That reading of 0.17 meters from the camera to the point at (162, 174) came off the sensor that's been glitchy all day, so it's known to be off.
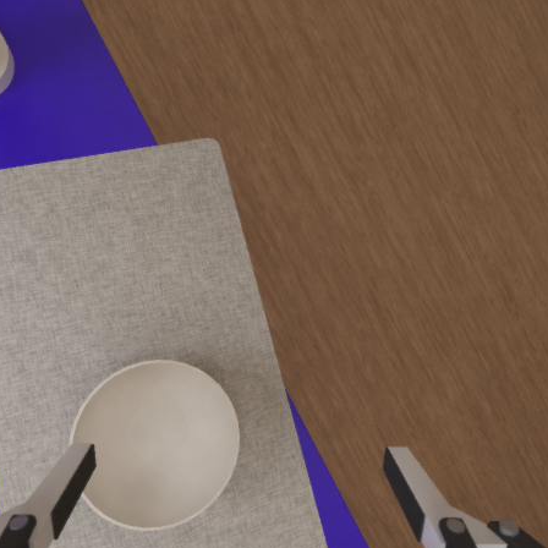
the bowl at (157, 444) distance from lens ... 0.431 meters
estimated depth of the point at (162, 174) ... 0.483 meters
